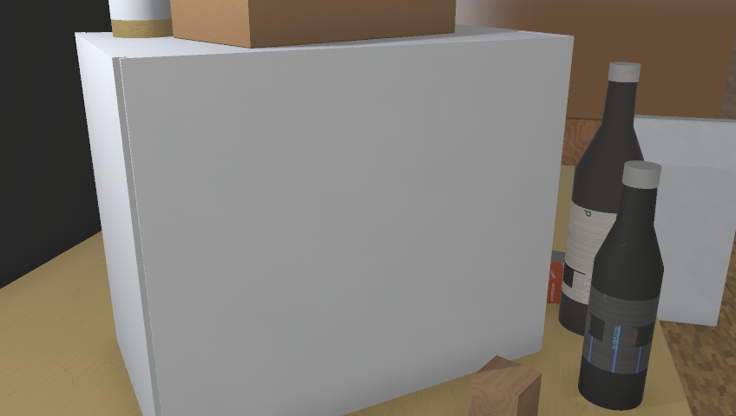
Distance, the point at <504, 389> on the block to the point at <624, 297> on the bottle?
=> ~13.4 cm
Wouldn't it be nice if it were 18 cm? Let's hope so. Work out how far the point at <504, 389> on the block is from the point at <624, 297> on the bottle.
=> ~13.4 cm
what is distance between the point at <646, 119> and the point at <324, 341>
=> ~167.7 cm
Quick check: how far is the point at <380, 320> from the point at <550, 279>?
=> ~30.3 cm
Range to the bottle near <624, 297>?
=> ~58.4 cm
